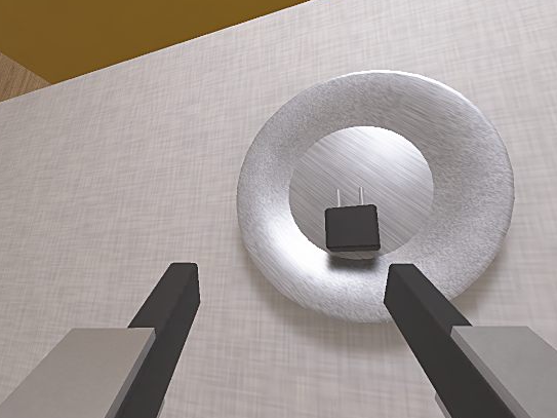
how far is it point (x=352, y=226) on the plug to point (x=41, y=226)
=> 42.5 cm or so.
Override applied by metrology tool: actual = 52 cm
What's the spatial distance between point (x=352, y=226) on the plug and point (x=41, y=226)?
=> 52 cm
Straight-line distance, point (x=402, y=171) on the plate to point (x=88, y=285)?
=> 44.4 cm
